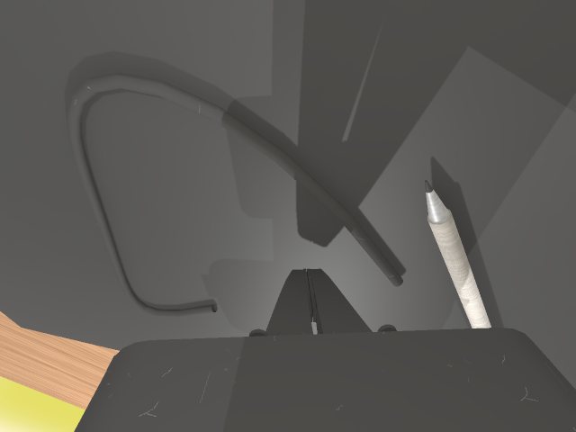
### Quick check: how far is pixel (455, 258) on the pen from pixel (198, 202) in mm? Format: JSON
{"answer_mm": 100}

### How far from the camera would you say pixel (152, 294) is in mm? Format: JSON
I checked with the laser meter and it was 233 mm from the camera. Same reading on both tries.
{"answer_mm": 233}

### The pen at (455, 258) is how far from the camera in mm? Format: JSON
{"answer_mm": 130}

